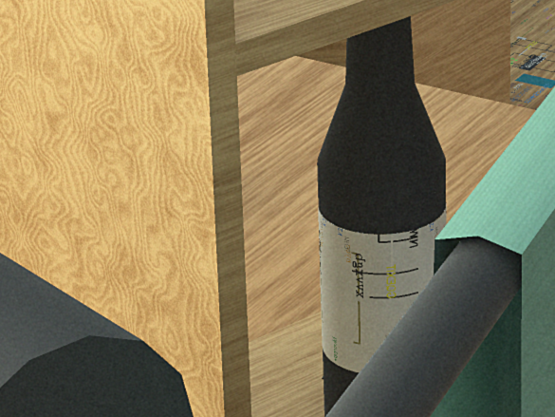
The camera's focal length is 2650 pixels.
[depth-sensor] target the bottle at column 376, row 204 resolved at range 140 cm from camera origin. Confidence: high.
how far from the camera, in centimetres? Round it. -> 140 cm
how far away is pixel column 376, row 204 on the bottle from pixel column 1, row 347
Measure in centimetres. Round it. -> about 47 cm
